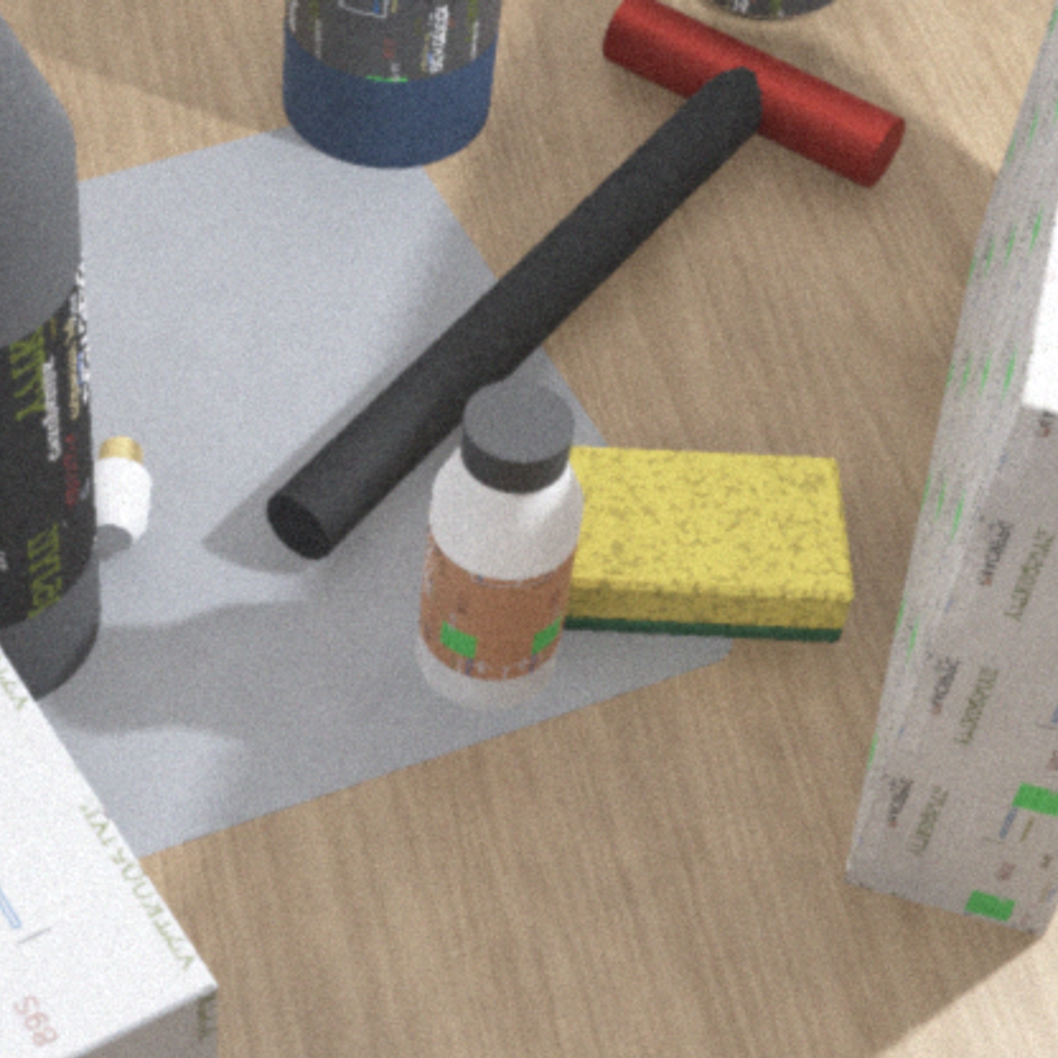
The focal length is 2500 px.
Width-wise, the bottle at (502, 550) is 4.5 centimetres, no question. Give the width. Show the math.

Real size ~ 4.5 cm (your figure)
So the width is 4.5 cm.
